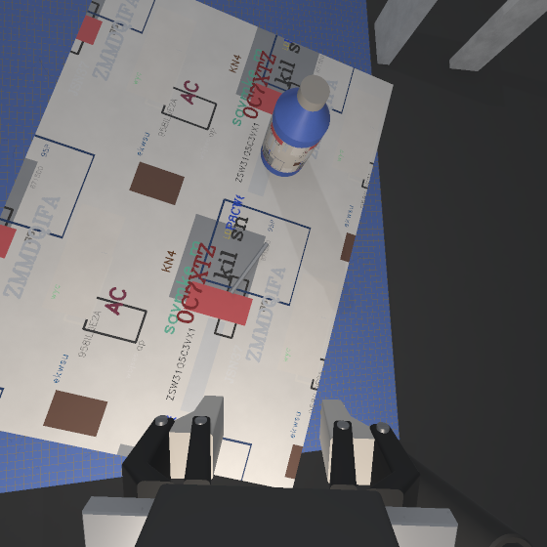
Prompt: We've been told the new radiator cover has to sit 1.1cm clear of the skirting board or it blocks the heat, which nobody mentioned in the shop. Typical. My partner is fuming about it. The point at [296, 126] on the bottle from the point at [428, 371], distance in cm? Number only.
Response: 133

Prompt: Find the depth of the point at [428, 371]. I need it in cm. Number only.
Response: 139.3

